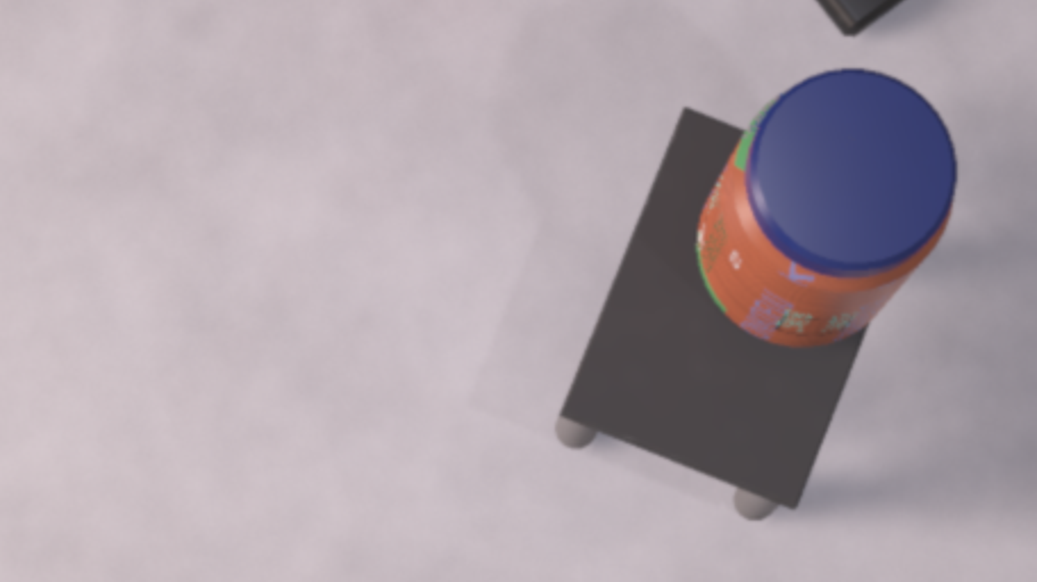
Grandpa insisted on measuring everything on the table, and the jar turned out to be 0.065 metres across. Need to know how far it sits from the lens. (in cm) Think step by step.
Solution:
Physical size = 6.5 cm, as given
Endpoints: (742, 136), (908, 274)
Apparent size = √((908 - 742)² + (274 - 136)²) = 216 px
Focal length ≈ 3760 px
Distance from the camera = focal length × physical size / apparent size = 3760 × 6.5 / 216 = 113.1 cm
